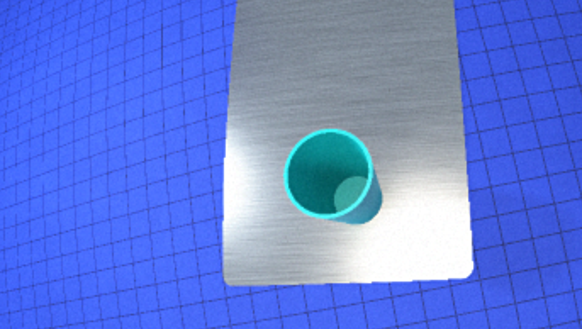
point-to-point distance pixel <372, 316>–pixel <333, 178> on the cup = 13.6 centimetres
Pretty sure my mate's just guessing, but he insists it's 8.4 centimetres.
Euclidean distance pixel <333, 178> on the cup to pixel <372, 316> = 13.6 centimetres
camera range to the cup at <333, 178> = 50.5 centimetres
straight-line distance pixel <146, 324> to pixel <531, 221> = 42.1 centimetres
